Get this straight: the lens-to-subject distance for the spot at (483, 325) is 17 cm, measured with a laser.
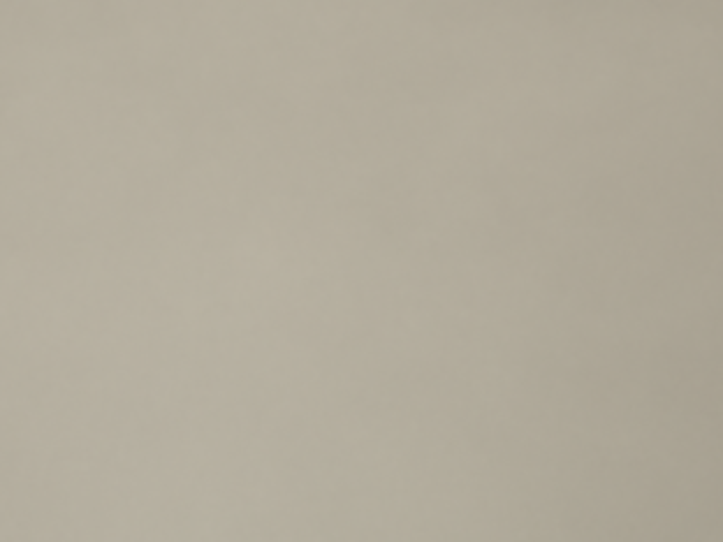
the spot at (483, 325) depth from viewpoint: 17 cm
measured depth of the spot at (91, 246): 18 cm
